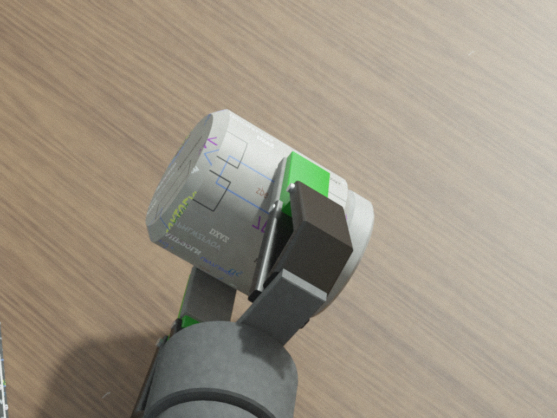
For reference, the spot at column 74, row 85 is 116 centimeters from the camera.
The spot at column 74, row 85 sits 116 centimeters from the camera.
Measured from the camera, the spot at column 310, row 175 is 90.1 centimeters away.
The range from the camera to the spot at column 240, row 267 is 92.3 centimeters.
